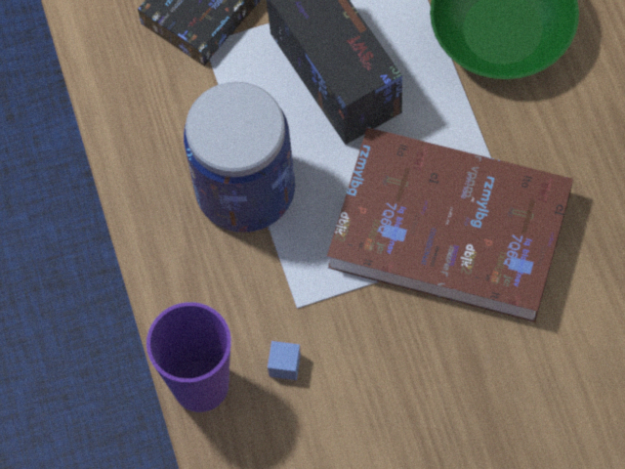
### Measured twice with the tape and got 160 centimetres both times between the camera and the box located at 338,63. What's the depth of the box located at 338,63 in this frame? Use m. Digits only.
1.6

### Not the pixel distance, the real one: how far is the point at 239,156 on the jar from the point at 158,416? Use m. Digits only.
0.68

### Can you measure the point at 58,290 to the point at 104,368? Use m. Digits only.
0.1

